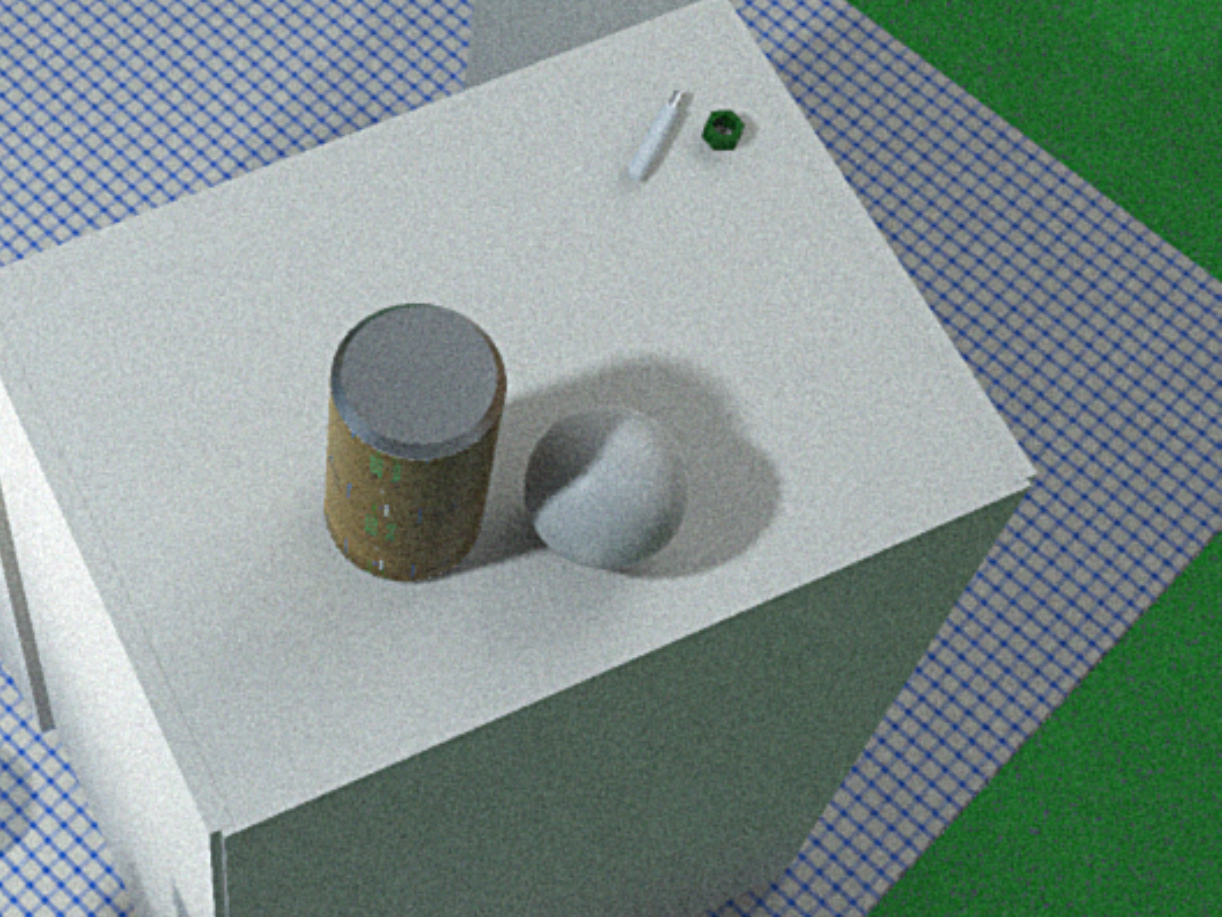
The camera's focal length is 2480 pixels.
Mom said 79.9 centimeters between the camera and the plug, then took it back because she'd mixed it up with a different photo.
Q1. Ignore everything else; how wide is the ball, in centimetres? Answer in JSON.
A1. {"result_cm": 6.5}

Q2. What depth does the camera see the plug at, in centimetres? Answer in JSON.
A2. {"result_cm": 110.8}

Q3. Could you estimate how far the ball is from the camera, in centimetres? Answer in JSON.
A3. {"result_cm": 97.1}

